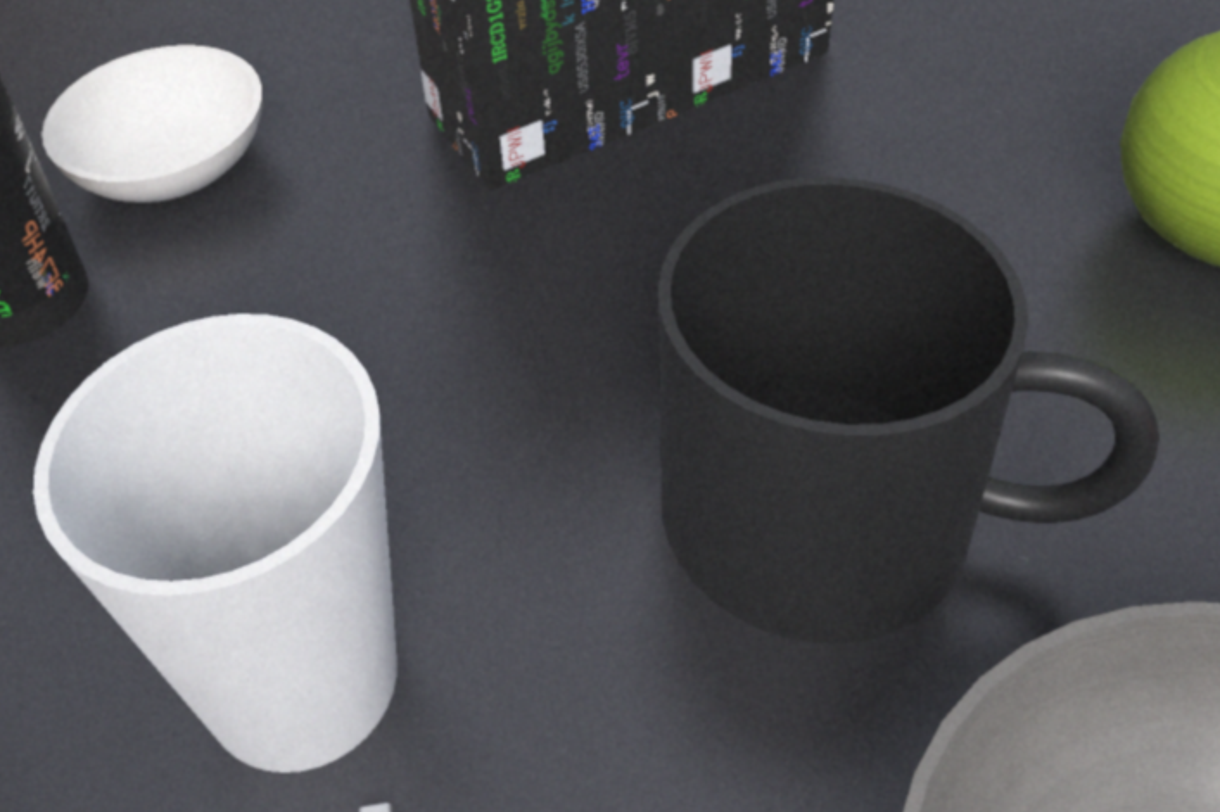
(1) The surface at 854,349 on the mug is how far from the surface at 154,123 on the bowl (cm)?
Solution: 30.8 cm
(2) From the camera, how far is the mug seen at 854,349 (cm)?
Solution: 38.8 cm
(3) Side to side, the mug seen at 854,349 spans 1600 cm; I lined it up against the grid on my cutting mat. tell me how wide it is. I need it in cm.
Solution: That 1600 cm doesn't fit this picture. I'd estimate 11 cm.
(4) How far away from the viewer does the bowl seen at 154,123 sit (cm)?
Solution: 54.6 cm
